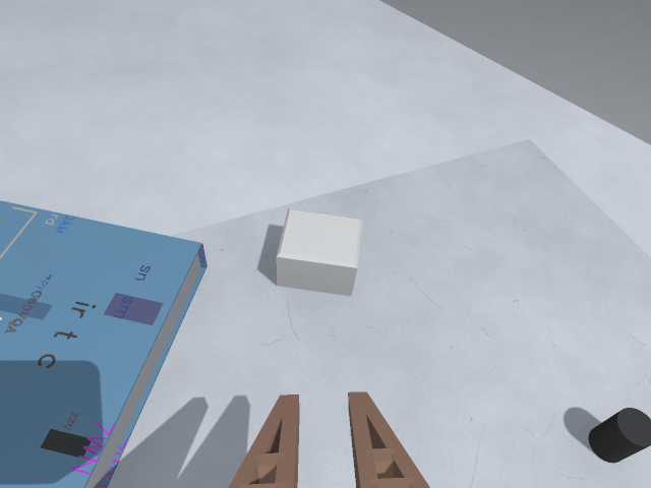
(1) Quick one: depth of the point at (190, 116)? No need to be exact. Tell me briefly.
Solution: Depth: 30 centimetres.
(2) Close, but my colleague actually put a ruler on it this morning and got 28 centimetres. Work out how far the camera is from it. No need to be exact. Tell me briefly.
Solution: Based on your figure, 28 centimetres.
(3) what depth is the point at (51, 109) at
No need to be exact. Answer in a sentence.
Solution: That's 28 centimetres.
